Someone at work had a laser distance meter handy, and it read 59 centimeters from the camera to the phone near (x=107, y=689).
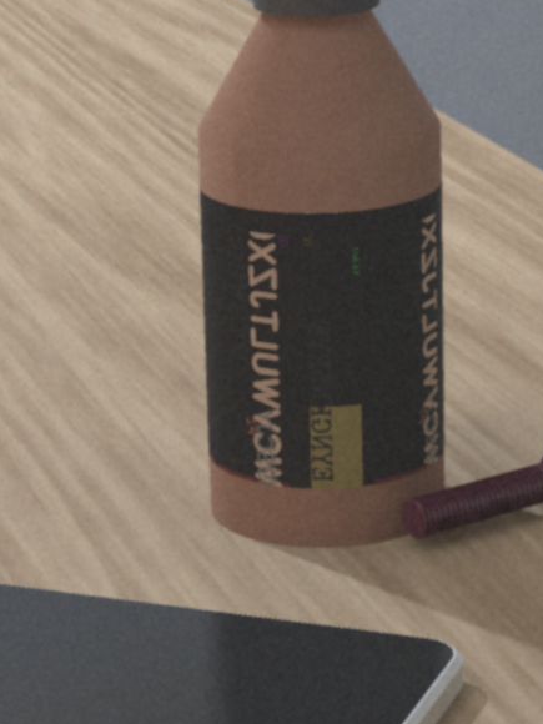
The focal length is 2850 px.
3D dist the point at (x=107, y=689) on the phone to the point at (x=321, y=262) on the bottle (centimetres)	12.4
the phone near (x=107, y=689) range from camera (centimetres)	59
